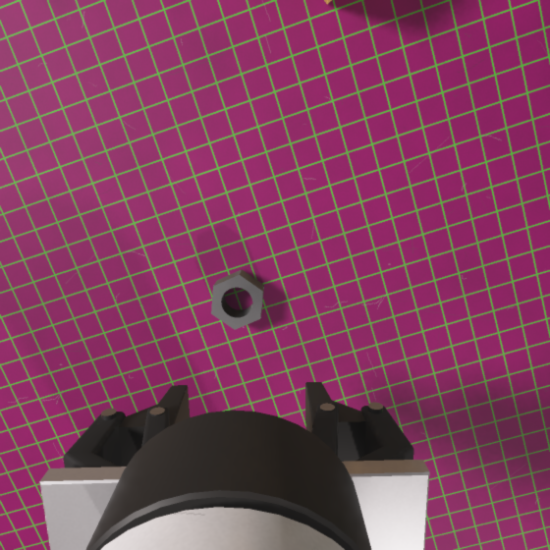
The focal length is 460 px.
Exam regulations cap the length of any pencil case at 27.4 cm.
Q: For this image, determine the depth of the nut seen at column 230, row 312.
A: 24.4 cm
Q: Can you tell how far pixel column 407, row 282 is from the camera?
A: 24.7 cm
